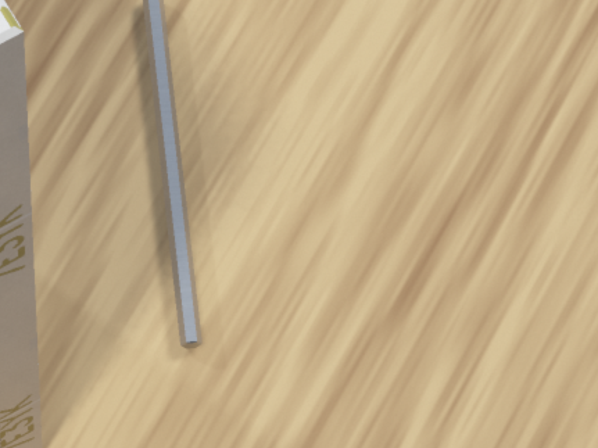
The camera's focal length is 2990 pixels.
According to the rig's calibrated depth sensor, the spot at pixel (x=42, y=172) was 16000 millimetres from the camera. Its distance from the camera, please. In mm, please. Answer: 16000 millimetres can't be right. It looks like about 505 millimetres.
